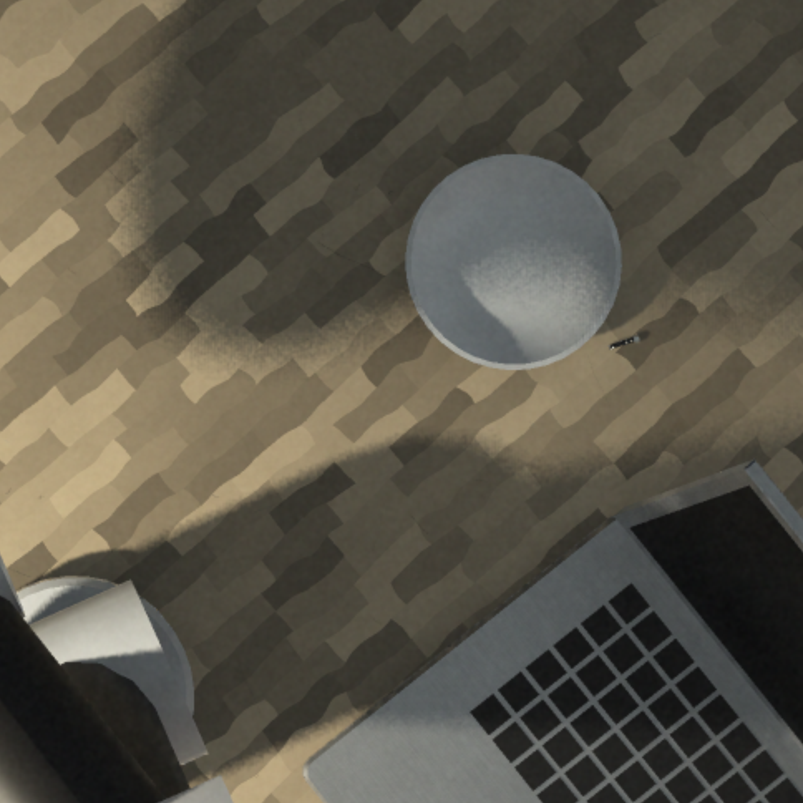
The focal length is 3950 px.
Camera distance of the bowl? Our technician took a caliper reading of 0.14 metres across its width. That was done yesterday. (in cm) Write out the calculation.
Real span = 14.0 cm (as stated)
Opposite edges: (437, 186), (588, 337)
Span in pixels = √((588 - 437)² + (337 - 186)²) = 214 px
Depth = focal length · real span / span in pixels = 3950 · 14.0 / 214 = 258.4 cm
